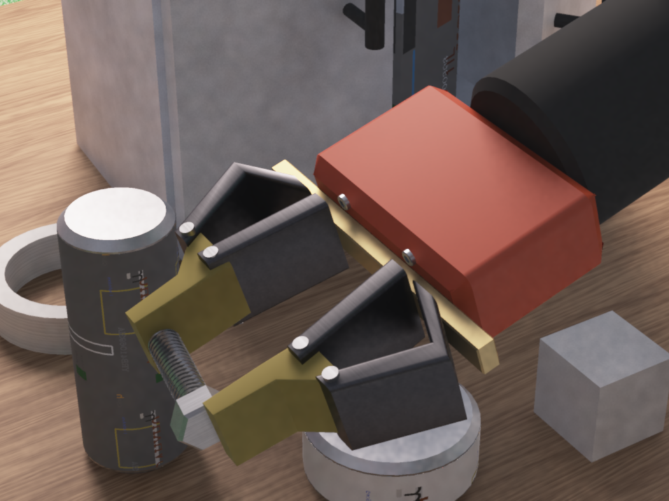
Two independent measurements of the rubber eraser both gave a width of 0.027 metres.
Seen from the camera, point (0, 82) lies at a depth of 1.083 metres.
